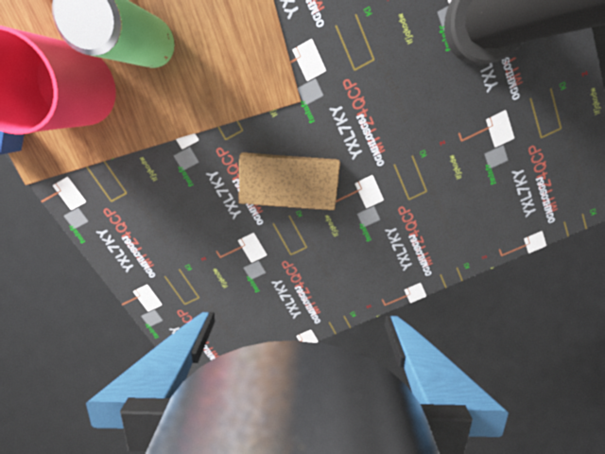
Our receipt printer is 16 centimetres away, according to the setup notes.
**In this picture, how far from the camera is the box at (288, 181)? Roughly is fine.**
44 centimetres.

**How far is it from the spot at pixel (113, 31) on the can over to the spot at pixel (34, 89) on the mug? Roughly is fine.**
20 centimetres.

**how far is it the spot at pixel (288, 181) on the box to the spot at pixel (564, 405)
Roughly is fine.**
160 centimetres.

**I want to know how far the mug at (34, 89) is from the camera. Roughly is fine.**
41 centimetres.

